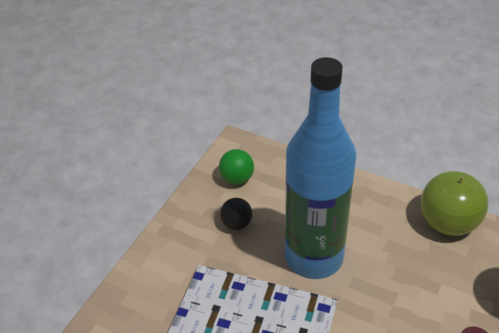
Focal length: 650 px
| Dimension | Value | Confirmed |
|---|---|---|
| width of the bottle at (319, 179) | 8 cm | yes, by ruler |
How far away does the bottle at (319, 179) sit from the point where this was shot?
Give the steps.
Real span = 8.0 cm (your figure)
Edge pixels: (285, 164), (353, 171)
Span in the image = sqrt((353 - 285)**2 + (171 - 164)**2) = 68 px
Distance = focal length * real span / span in the image = 650 * 8.0 / 68 = 76.5 cm
